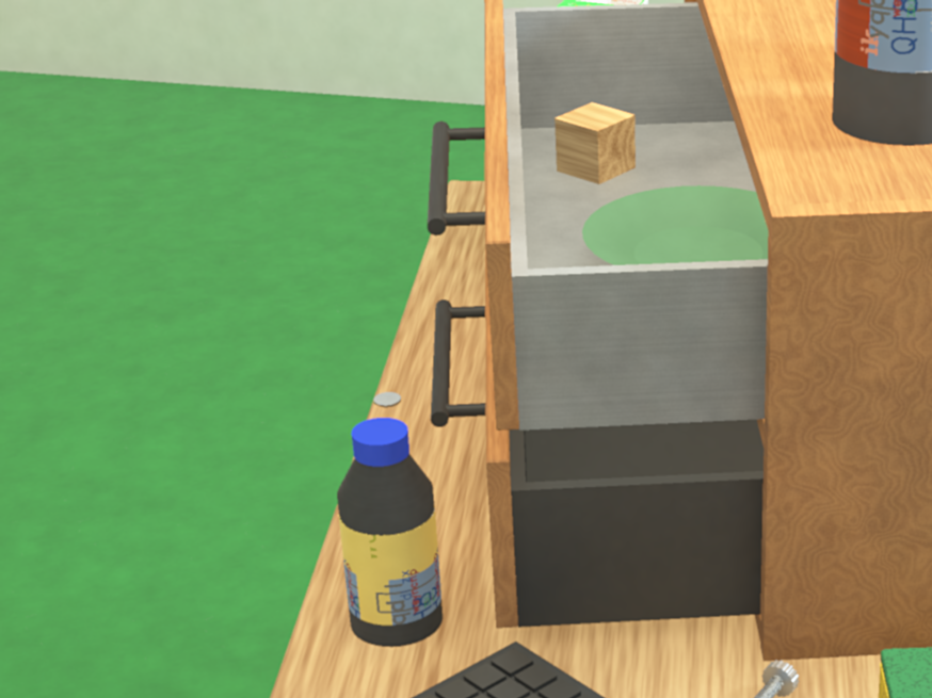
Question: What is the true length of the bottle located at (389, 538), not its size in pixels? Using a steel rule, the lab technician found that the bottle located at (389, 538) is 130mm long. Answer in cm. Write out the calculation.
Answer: Actual size ~ 13.0 cm (as stated)
Answer: 13.0 cm
